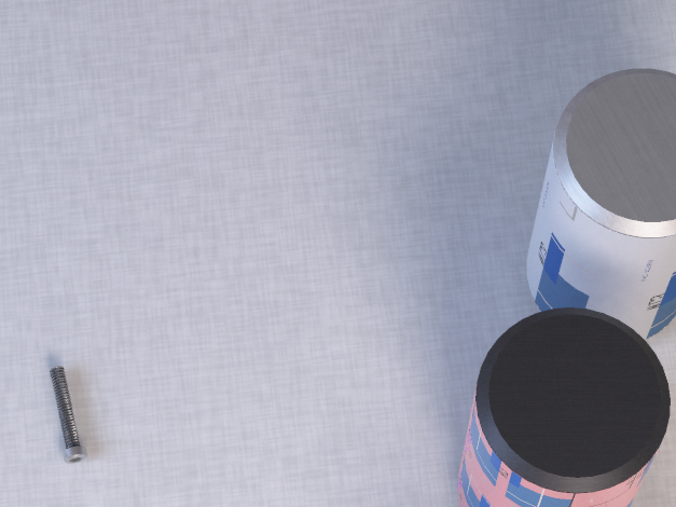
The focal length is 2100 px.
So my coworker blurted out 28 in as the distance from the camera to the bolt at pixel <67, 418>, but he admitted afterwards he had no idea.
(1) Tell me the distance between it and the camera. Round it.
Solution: 32 in.
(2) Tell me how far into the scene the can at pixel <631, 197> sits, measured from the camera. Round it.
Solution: 29 in.
